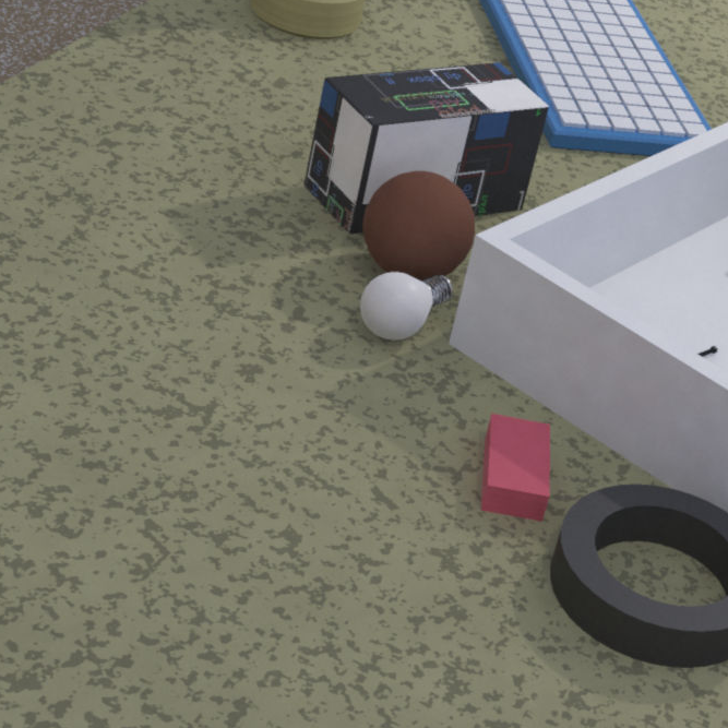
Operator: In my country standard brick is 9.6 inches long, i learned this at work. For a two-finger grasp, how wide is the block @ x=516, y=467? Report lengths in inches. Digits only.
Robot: 1.4
